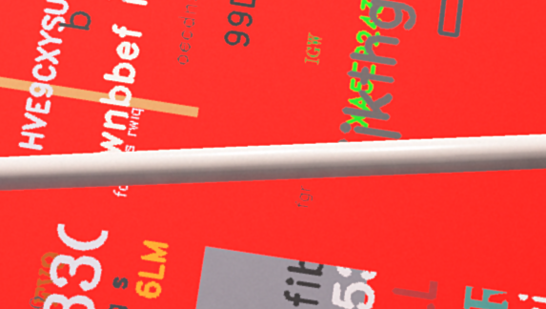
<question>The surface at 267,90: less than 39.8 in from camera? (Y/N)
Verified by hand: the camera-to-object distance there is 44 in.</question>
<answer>N</answer>
